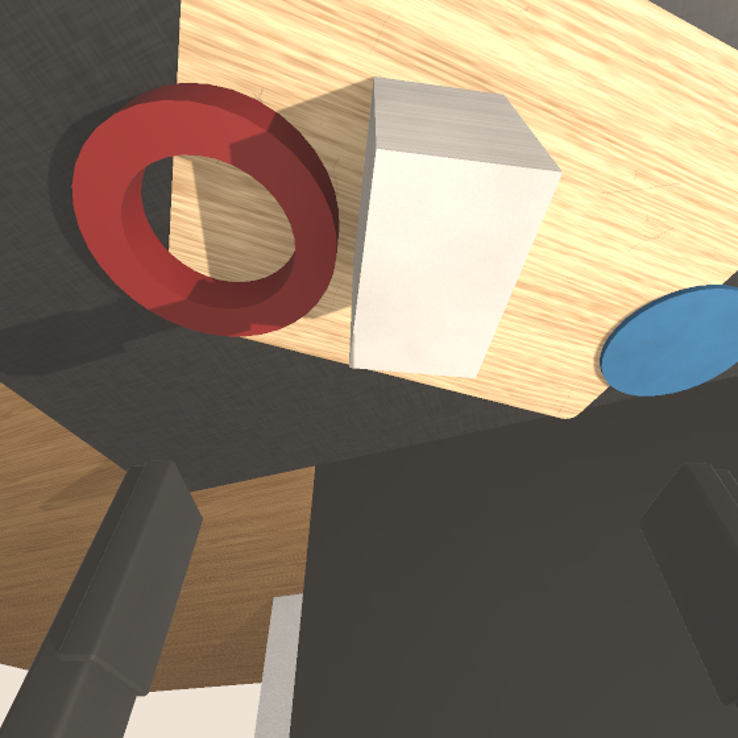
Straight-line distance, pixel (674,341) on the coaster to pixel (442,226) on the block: 214 millimeters.
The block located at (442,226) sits 139 millimeters from the camera.
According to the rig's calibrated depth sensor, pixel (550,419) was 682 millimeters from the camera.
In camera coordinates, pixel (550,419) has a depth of 682 millimeters.
